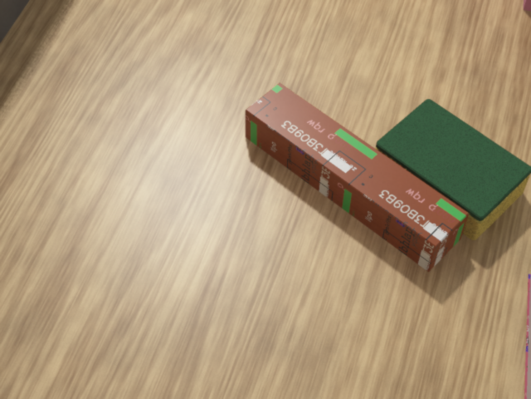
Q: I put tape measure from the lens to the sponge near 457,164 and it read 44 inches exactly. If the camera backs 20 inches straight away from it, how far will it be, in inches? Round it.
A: 64 inches
